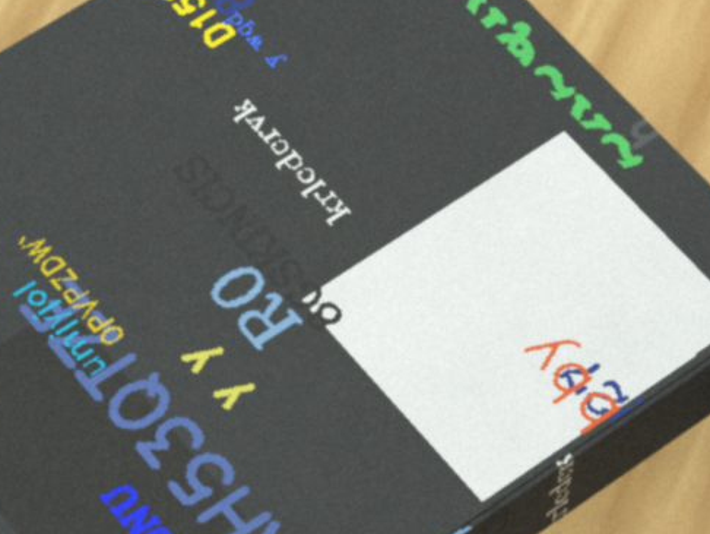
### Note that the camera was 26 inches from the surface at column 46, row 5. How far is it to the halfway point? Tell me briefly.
That comes to 13 inches.

